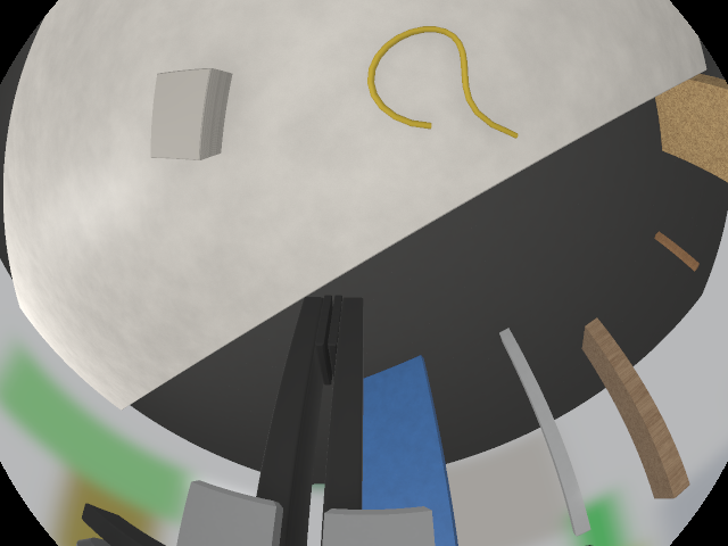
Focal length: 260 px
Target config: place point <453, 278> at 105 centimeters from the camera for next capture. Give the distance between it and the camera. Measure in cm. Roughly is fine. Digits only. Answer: 110
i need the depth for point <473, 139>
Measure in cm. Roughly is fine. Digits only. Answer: 17
